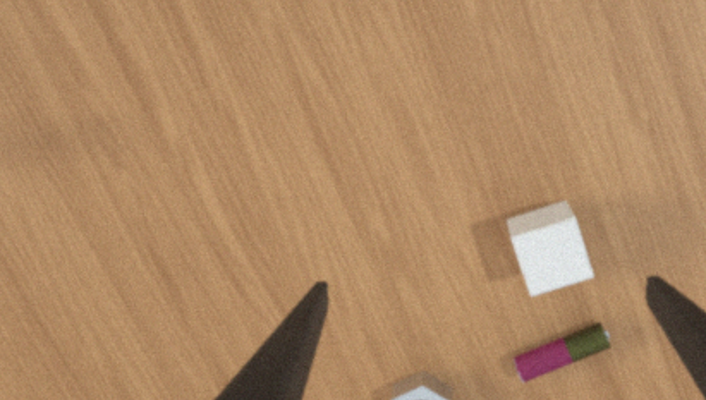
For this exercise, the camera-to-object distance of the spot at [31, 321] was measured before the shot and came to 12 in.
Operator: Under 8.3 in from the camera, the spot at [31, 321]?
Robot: no
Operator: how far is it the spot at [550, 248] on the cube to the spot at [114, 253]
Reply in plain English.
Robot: I get 6.5 in.
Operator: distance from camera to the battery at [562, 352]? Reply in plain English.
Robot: 10.6 in from the camera.
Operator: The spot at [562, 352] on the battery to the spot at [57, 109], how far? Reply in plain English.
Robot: It comes to 8.1 in.
